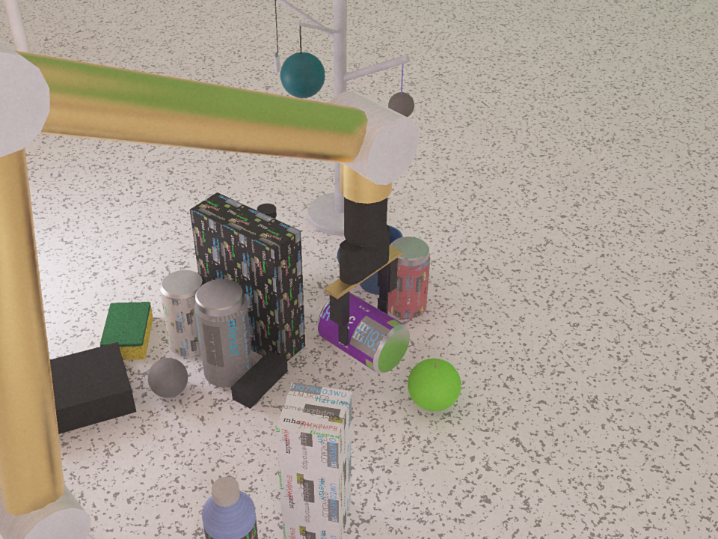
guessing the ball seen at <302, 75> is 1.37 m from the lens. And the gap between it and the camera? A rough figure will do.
Looks like 1.23 m.
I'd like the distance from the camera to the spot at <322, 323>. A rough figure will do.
The depth is 1.16 m.
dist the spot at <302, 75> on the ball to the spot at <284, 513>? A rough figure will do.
Looks like 0.61 m.
